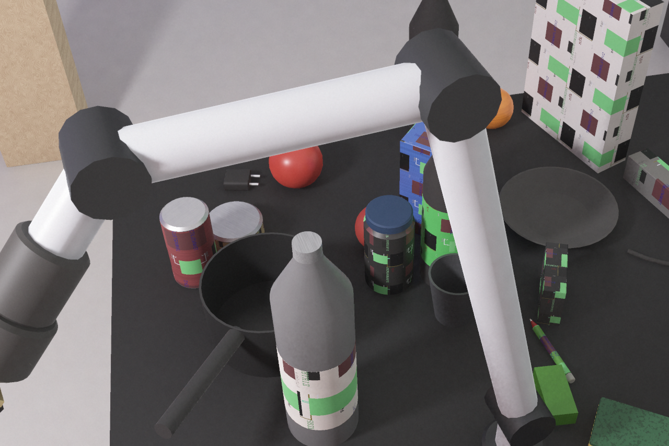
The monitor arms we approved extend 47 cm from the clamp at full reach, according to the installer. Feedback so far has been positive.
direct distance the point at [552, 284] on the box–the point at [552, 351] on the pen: 8.6 cm
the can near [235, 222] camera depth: 130.1 cm
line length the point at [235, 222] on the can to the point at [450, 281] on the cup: 32.5 cm
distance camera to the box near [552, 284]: 114.8 cm
